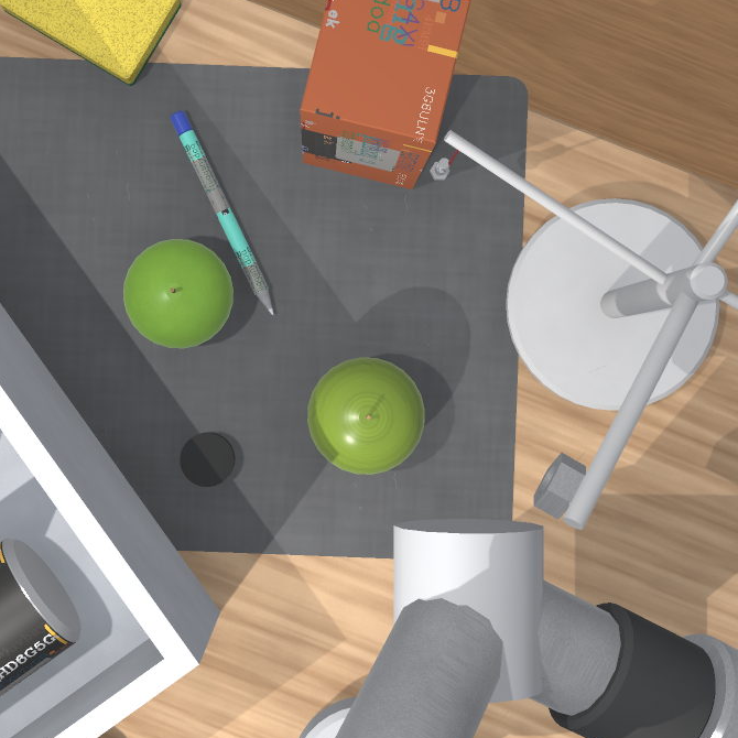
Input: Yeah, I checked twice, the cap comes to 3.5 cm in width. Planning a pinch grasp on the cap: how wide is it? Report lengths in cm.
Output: 3.5 cm
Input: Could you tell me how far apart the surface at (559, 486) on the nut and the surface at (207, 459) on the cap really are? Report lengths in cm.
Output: approximately 29.3 cm
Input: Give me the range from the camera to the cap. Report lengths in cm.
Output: approximately 96.7 cm
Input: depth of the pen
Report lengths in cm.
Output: approximately 97.3 cm
